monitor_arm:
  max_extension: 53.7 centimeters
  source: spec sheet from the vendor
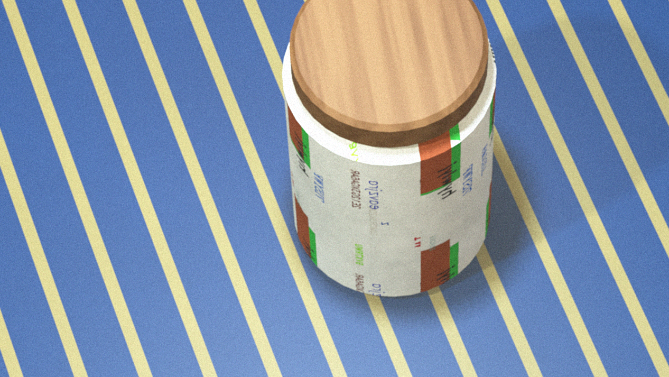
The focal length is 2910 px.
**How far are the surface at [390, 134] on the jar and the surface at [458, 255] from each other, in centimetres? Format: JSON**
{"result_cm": 10.6}

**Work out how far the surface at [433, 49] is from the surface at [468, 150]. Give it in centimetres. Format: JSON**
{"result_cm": 4.2}

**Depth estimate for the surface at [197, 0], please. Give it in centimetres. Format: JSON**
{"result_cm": 119.6}

